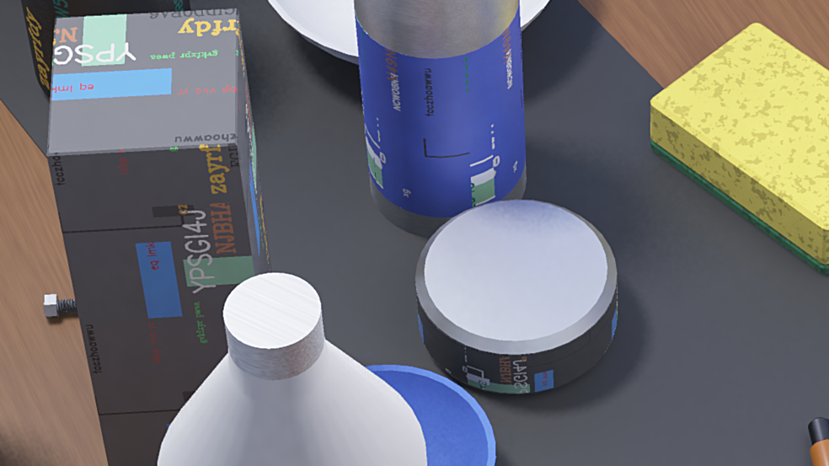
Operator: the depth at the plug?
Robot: 4.4 ft.
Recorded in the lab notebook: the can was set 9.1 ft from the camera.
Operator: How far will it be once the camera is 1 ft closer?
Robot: 8.1 ft.
